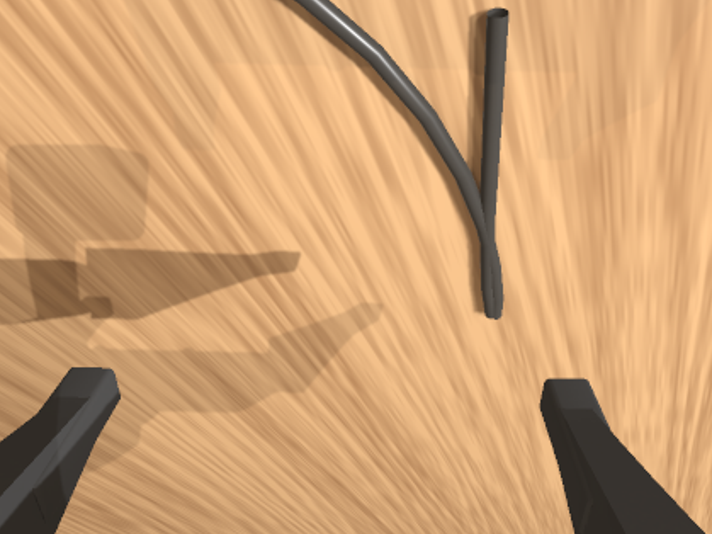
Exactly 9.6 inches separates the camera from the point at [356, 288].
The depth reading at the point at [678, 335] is 10.2 inches.
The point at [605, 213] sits 8 inches from the camera.
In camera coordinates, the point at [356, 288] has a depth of 9.6 inches.
